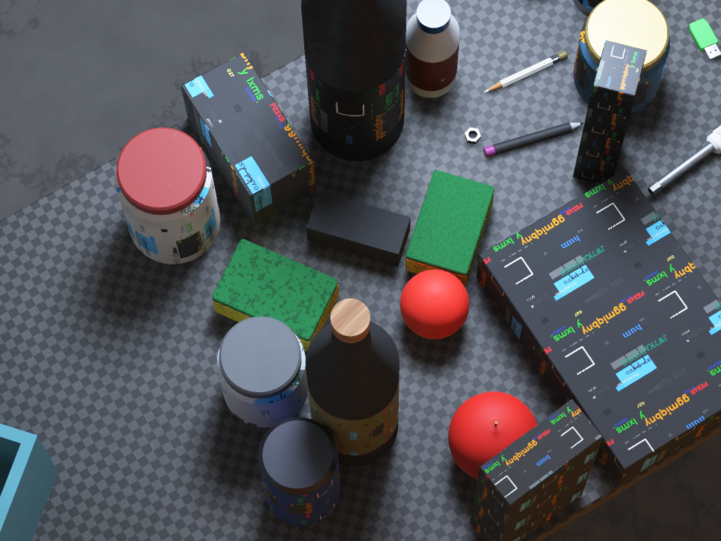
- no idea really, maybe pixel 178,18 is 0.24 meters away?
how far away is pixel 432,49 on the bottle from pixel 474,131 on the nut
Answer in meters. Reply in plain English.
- Going straight from pixel 474,131 on the nut to pixel 432,49 on the bottle covers 0.11 meters.
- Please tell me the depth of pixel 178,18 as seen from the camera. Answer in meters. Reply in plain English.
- The camera sees pixel 178,18 at a depth of 2.76 meters.
